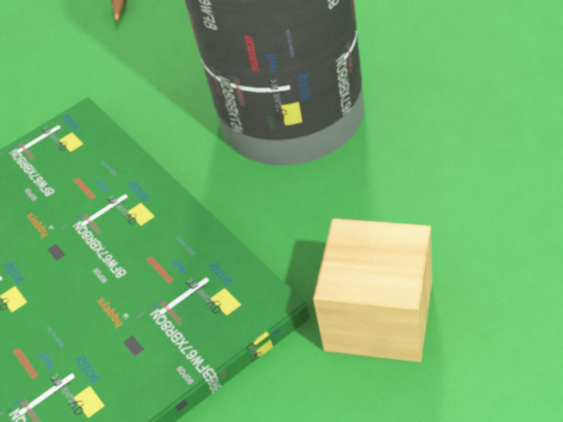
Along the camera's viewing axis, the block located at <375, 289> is 272mm out.
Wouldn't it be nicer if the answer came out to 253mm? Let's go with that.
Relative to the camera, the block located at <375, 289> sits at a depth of 272mm.
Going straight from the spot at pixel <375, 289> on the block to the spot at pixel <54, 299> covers 122mm.
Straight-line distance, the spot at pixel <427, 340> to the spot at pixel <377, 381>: 23mm.
